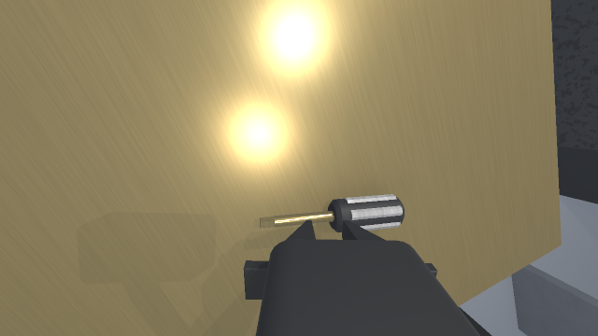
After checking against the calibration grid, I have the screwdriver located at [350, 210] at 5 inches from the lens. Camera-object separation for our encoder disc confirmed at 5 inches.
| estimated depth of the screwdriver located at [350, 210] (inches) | 5 |
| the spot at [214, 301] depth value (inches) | 5 |
